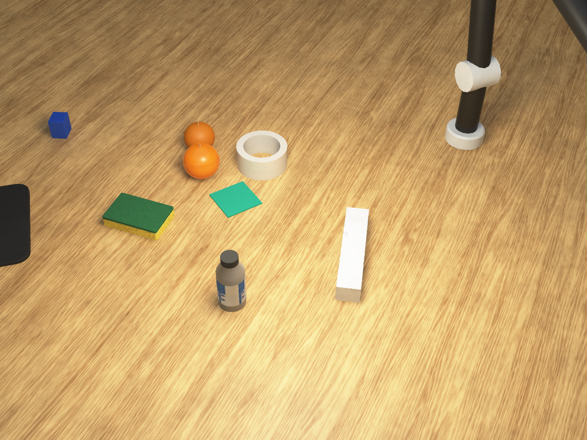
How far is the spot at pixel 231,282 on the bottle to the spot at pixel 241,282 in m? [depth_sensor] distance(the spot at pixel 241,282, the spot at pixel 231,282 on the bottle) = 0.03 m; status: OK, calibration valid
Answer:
0.03 m
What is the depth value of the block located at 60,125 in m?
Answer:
2.2 m
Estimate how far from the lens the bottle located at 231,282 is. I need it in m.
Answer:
1.69 m
